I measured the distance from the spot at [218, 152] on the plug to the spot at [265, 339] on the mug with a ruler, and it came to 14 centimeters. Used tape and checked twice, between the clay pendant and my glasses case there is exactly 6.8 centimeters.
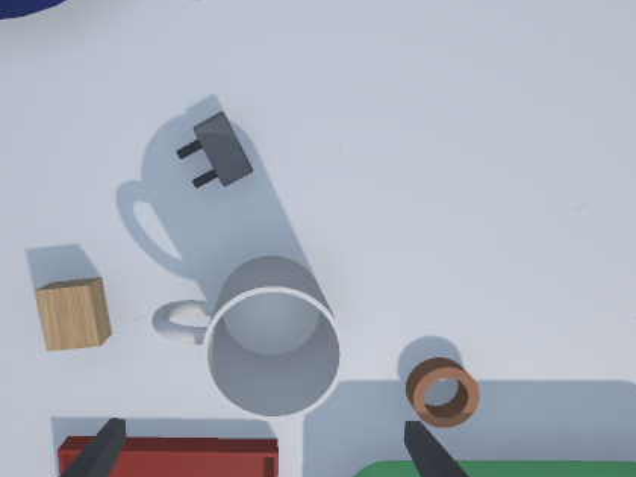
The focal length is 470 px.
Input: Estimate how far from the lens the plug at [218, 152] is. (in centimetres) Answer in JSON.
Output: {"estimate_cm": 31.4}
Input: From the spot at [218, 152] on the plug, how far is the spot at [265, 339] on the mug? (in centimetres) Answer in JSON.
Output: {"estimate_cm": 14}
